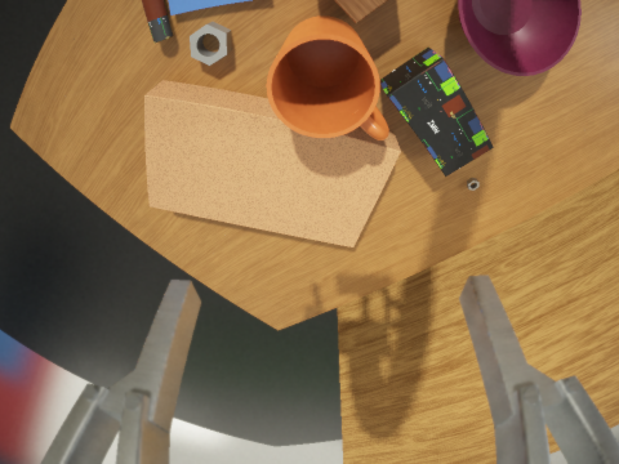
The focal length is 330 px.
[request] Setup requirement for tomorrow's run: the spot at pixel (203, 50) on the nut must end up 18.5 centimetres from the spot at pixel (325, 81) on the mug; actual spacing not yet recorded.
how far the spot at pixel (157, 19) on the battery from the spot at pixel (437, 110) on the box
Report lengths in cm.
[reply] 24.5
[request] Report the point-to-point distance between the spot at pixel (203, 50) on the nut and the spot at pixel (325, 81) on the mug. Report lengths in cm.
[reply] 11.1
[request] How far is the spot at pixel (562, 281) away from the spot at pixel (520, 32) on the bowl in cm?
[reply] 45.7
